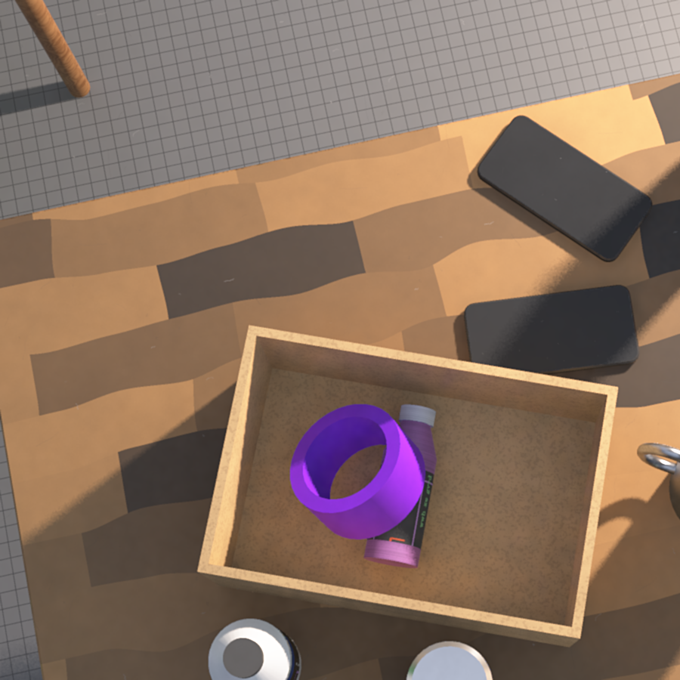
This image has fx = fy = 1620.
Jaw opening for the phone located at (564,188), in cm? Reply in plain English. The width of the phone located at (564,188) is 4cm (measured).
4cm wide.
